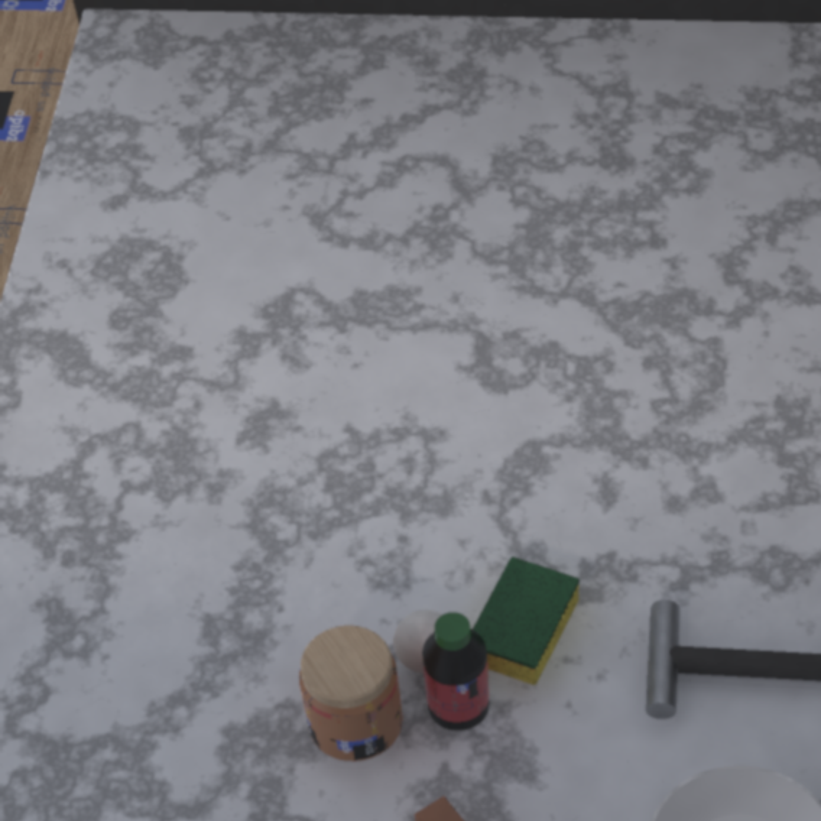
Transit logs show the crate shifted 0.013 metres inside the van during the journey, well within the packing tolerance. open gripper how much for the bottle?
0.05 metres
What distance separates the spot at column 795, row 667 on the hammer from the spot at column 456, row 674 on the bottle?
0.3 metres
